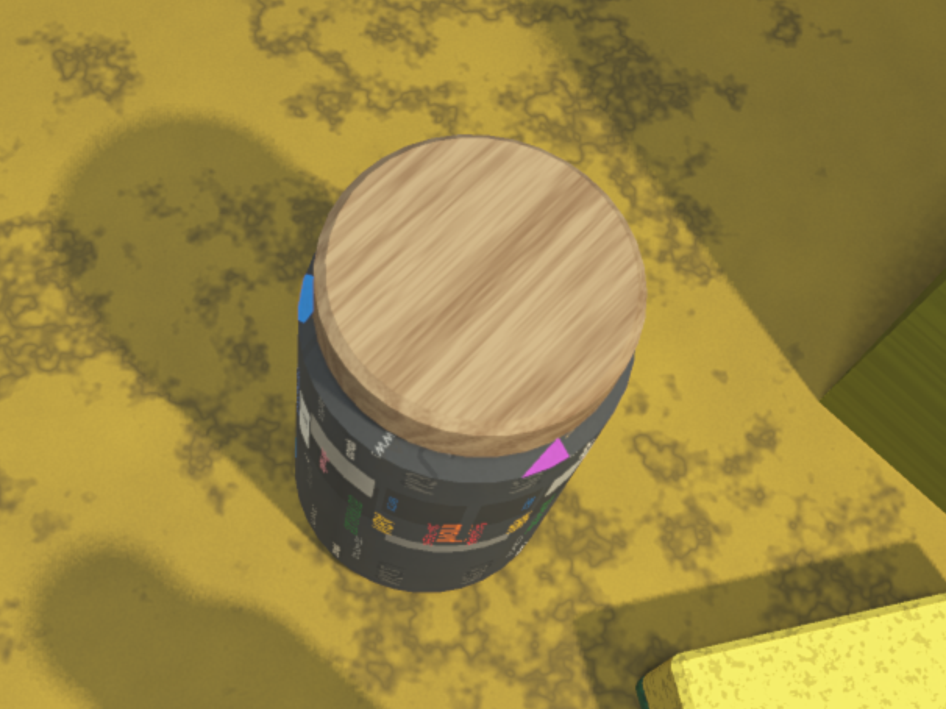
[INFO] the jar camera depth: 223 mm.
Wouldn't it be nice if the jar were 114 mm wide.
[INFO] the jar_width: 61 mm.
